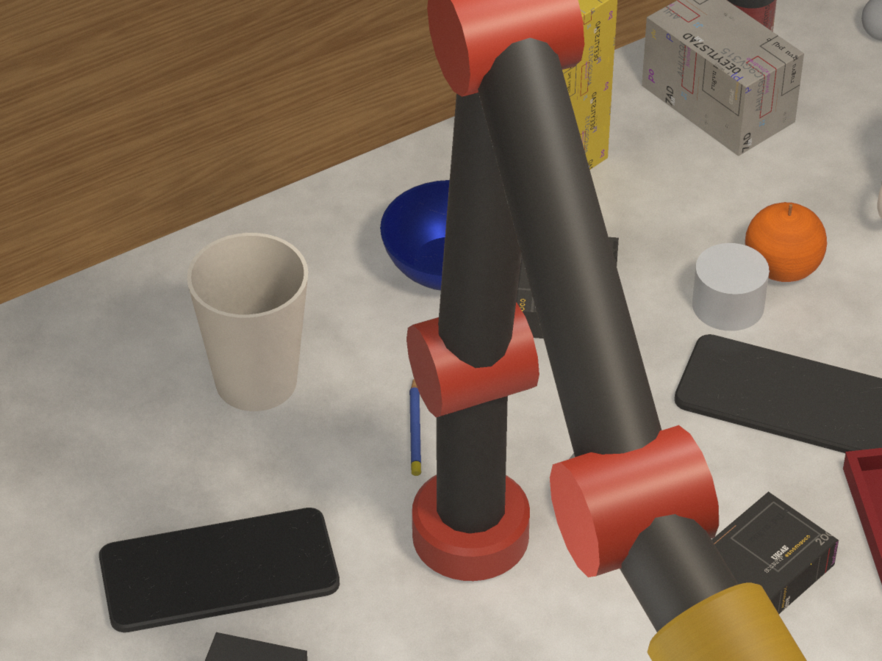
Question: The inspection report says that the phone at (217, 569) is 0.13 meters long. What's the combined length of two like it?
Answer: 0.26 meters.

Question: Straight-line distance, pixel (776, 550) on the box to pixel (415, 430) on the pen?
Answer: 0.23 meters.

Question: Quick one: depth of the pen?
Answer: 1.49 meters.

